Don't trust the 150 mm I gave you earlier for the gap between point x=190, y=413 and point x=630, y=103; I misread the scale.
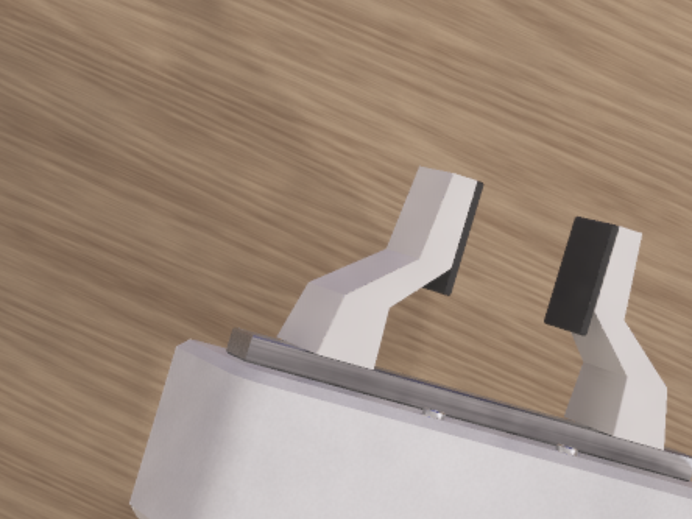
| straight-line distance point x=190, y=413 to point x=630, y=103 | 181 mm |
